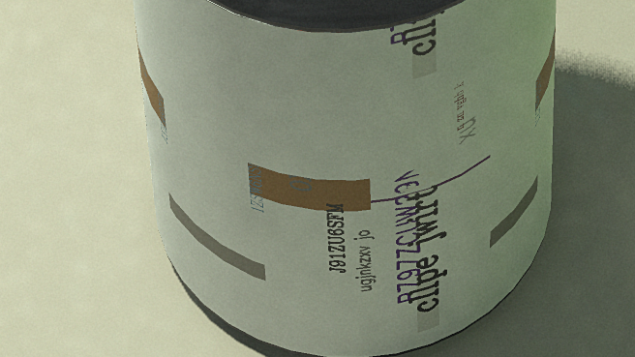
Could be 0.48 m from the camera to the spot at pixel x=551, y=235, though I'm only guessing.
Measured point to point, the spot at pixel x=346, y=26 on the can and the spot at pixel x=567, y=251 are 0.12 m apart.
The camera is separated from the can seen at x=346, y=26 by 0.72 m.
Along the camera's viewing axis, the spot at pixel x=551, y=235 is 0.82 m out.
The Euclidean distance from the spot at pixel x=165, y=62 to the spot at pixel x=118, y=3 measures 0.1 m.
